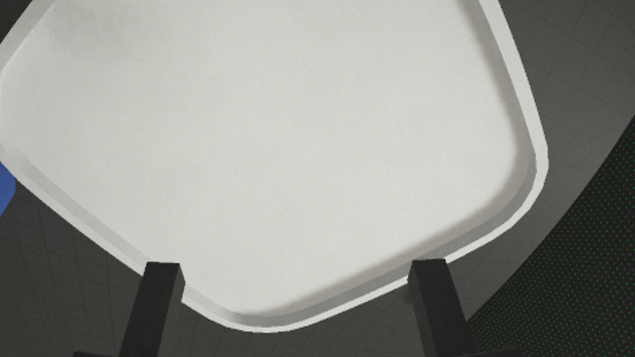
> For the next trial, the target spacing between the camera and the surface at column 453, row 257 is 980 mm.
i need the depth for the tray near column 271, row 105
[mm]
164 mm
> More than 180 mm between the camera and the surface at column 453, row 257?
yes
